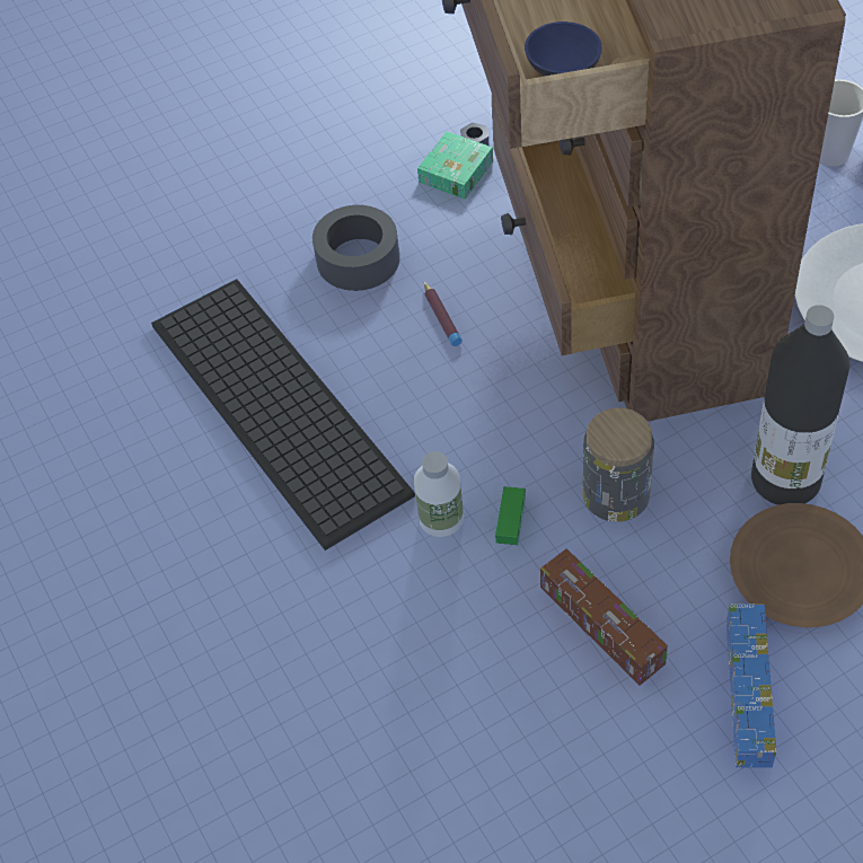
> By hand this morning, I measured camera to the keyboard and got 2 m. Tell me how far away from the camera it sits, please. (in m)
2 m
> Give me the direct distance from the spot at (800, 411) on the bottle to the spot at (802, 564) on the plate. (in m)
roughly 0.21 m
